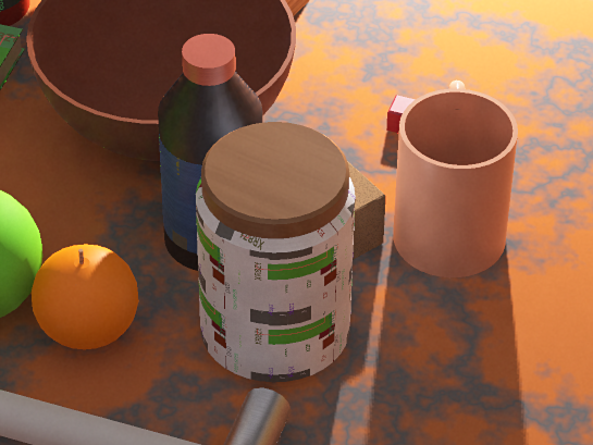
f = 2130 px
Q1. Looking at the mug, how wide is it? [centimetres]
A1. 6.8 cm

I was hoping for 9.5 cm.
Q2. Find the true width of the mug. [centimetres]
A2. 6.8 cm

